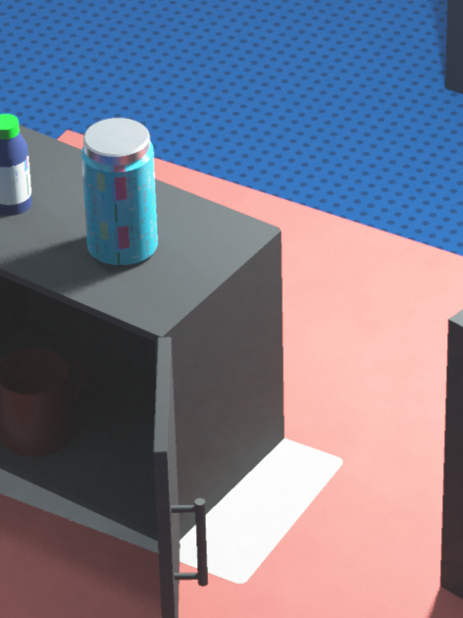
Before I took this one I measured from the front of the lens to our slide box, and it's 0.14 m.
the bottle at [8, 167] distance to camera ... 3.29 m
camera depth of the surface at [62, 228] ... 3.31 m
